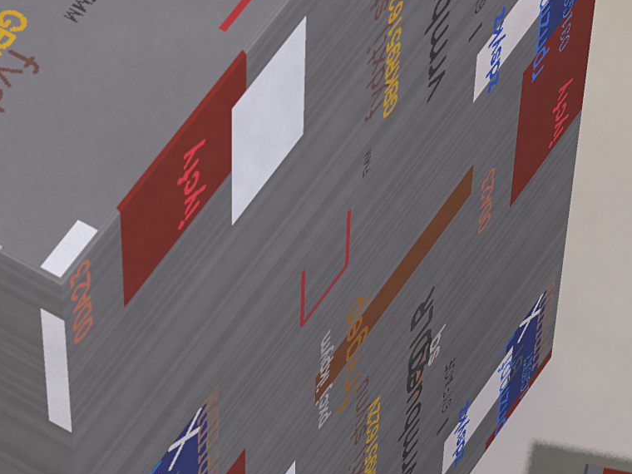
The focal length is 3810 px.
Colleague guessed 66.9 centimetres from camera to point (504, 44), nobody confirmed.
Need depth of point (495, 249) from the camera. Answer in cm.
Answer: 85.2 centimetres
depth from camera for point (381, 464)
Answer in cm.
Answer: 84.9 centimetres
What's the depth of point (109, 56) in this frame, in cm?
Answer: 64.4 centimetres
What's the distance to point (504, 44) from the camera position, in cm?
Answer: 78.3 centimetres
